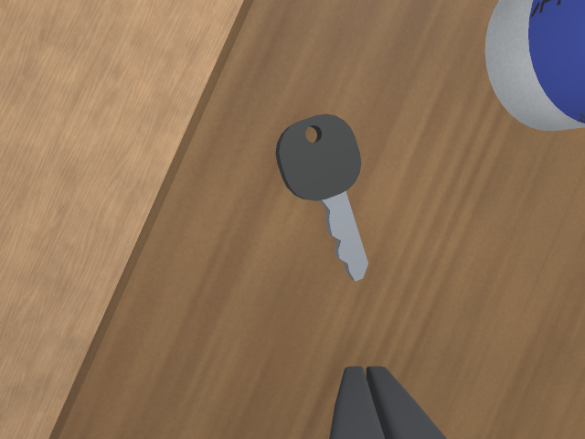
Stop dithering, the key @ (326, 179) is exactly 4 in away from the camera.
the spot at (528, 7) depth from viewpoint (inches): 4
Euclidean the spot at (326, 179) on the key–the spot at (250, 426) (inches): 2
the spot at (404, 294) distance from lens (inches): 4
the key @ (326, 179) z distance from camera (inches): 4
